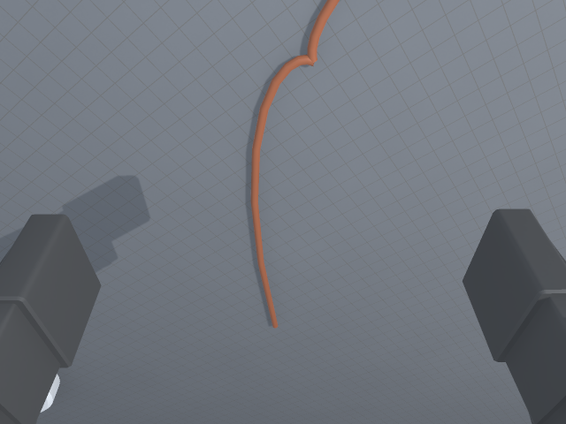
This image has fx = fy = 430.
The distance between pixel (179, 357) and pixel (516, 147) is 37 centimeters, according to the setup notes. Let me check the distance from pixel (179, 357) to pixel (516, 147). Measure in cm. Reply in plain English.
It comes to 37 centimeters.

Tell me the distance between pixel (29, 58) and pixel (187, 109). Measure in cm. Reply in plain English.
I get 9 centimeters.

